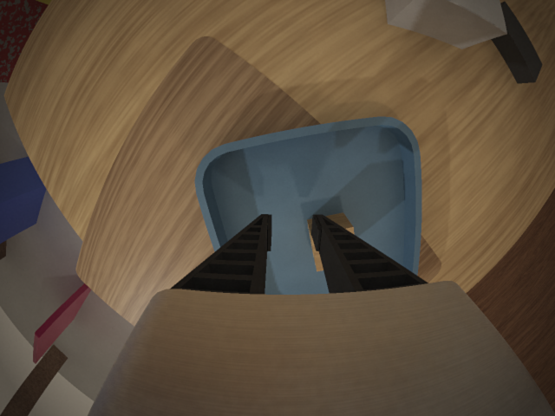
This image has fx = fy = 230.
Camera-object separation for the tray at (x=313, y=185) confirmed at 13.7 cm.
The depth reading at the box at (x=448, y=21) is 7.6 cm.
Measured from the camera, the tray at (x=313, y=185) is 13.7 cm away.
